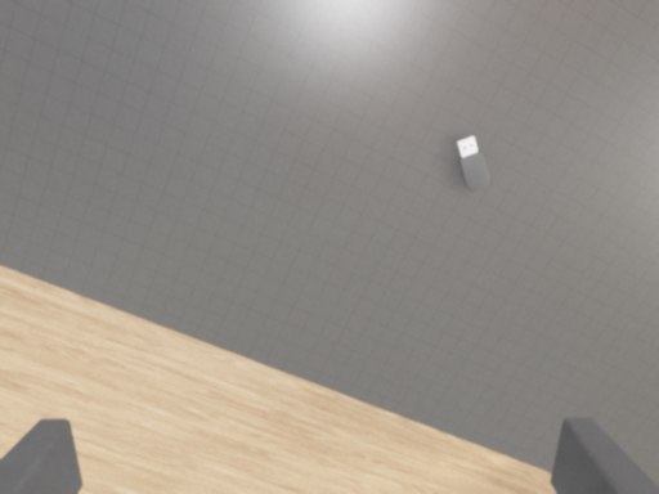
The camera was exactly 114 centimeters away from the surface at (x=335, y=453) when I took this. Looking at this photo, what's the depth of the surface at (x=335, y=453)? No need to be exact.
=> 114 centimeters, going by the figure you gave.
